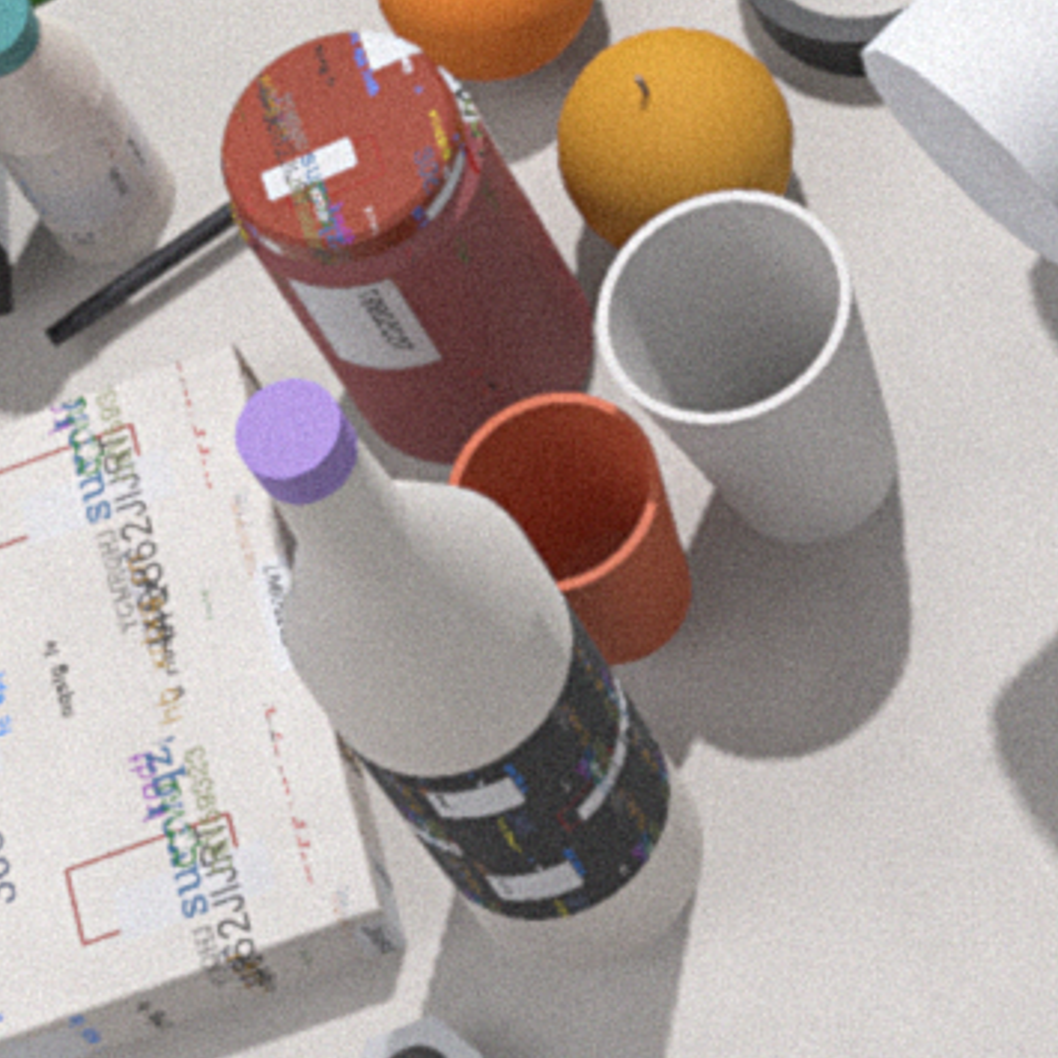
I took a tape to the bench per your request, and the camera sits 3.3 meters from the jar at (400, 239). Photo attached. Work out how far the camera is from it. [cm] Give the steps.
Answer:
Distance from the camera ≈ 330.0 cm (from the question)
There's nothing to calculate: the depth is 330.0 cm.
